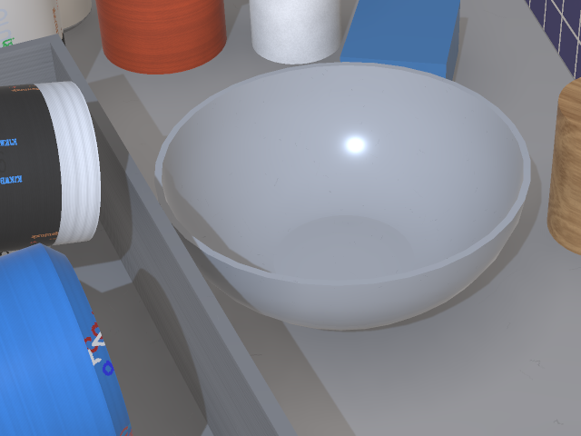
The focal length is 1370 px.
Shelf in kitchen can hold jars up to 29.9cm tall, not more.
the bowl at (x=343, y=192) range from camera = 63.8cm
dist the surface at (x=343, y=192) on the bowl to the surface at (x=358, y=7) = 13.1cm
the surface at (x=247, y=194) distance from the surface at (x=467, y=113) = 10.6cm
